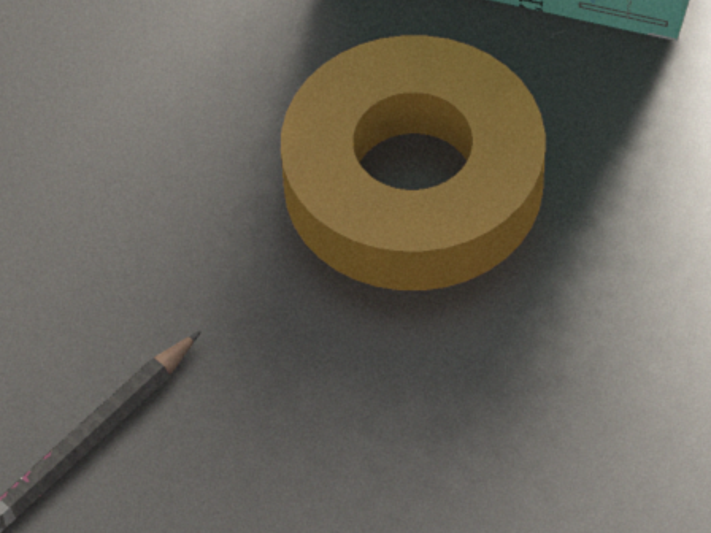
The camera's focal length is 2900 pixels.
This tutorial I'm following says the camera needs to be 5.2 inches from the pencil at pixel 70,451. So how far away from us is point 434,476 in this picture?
29 inches

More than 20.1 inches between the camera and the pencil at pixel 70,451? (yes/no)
yes

